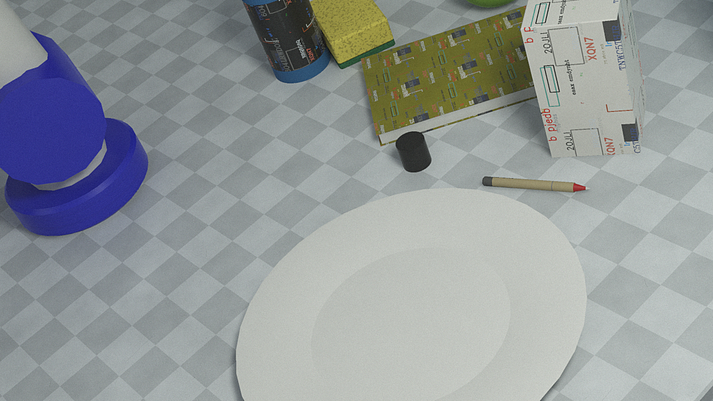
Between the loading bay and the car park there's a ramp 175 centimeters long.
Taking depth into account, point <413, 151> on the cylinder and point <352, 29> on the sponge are 20 centimeters apart.
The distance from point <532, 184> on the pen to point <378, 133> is 16 centimeters.
